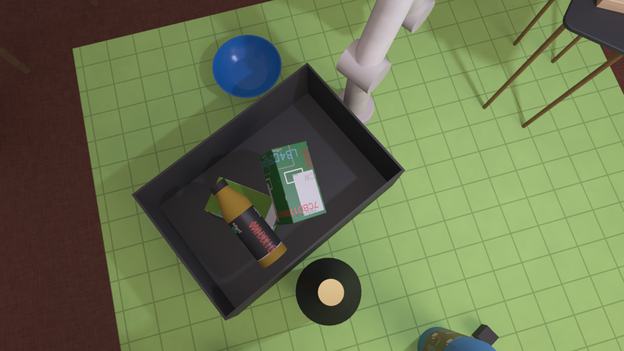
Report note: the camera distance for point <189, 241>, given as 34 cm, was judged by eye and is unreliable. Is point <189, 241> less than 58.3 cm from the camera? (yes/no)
No.
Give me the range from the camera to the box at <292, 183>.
It's about 70.3 cm away.
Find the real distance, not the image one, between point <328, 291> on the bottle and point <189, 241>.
Estimated: 40.7 cm.
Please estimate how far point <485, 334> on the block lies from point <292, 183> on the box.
43 cm or so.
